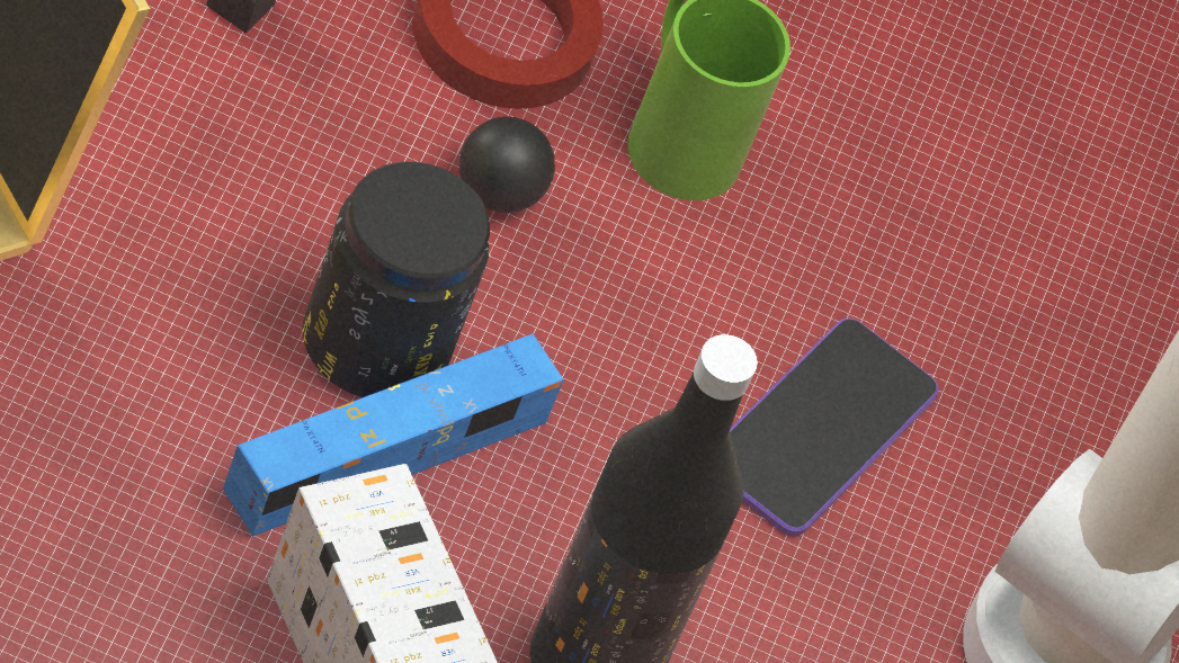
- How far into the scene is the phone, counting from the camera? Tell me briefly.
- It's 3.43 meters away.
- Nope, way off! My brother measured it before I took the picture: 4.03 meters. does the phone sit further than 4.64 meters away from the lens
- nope
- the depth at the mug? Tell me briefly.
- The camera is 4.03 meters from the mug.
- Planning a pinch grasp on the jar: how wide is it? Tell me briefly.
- 0.1 meters
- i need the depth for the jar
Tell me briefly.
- 3.86 meters.
